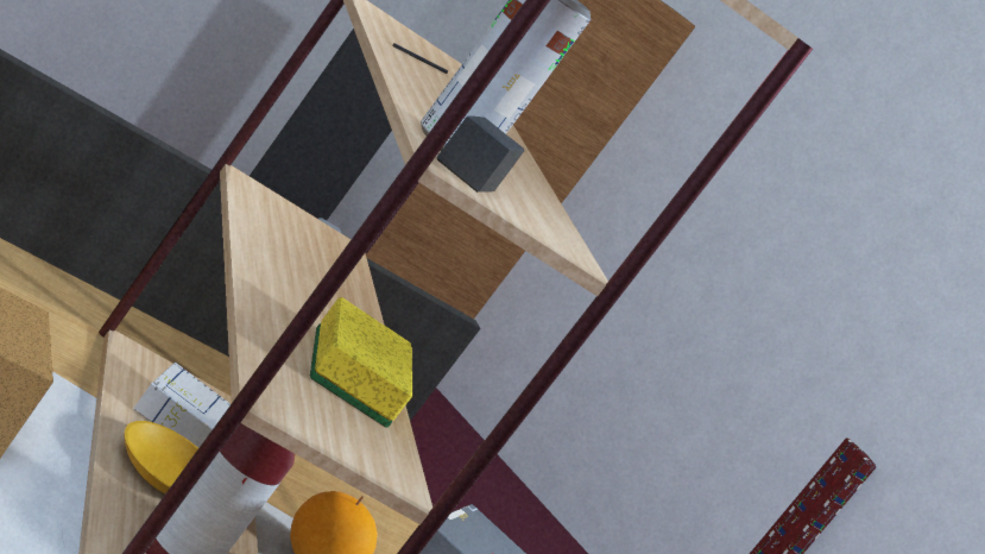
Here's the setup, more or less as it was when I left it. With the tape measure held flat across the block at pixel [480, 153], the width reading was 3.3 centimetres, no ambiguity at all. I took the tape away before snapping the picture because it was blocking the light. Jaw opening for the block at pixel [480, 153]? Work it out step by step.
Actual size ≈ 3.3 cm (given)
Answer: 3.3 cm
